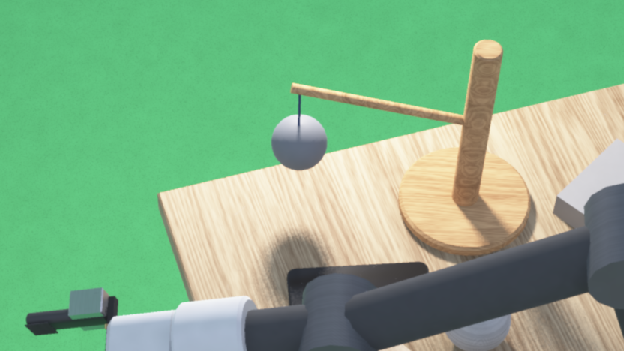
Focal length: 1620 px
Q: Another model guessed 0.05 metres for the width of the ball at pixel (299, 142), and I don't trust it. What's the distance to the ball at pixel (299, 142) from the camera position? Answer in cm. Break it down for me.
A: Actual span ≈ 5.6 cm
Endpoints: (271, 142), (327, 142)
Span in the image = 327 - 271 = 56 px
Distance from the camera = focal length · actual span / span in the image = 1620 · 5.6 / 56 = 162.0 cm
